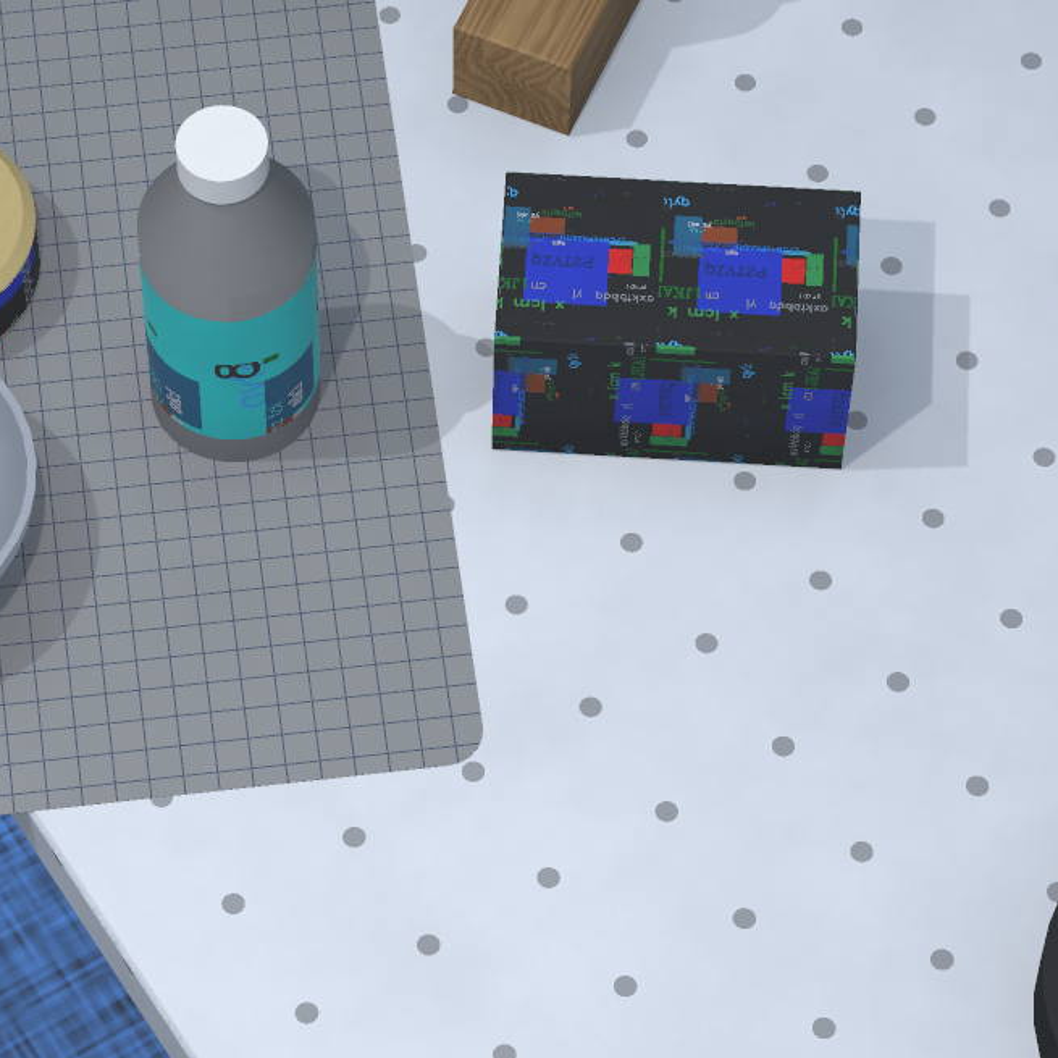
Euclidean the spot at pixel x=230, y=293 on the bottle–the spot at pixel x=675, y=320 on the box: 0.15 m.
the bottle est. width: 0.06 m.
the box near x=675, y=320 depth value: 1.74 m.
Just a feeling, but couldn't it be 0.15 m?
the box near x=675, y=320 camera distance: 1.74 m.
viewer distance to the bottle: 1.7 m.
